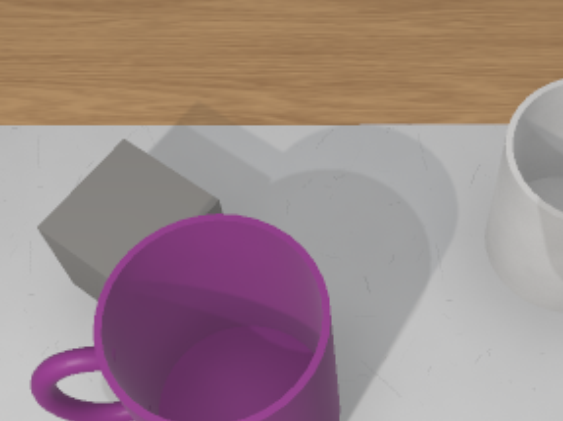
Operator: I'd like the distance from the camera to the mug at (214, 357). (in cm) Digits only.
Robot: 44.8
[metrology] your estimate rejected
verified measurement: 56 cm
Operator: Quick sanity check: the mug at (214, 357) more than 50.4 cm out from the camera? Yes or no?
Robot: yes
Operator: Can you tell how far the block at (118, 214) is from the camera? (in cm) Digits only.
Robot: 53.5
